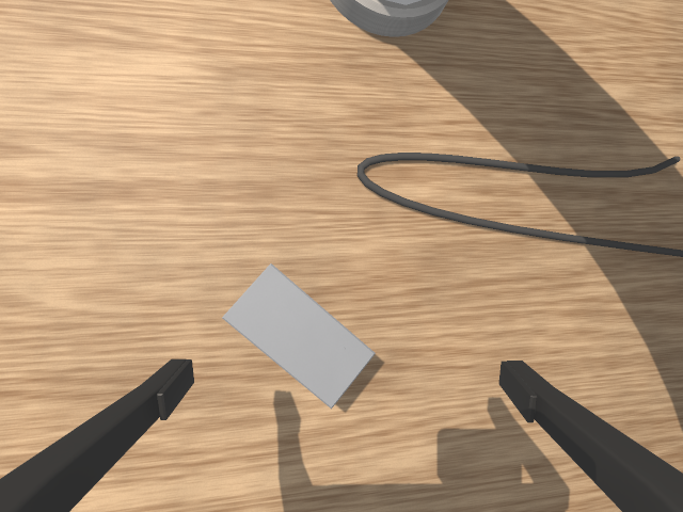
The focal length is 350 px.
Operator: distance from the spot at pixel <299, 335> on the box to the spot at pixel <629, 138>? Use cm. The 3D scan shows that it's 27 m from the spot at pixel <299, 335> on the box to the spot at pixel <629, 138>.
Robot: About 27.2 centimeters, going by the photo. Is 27 m a typo?
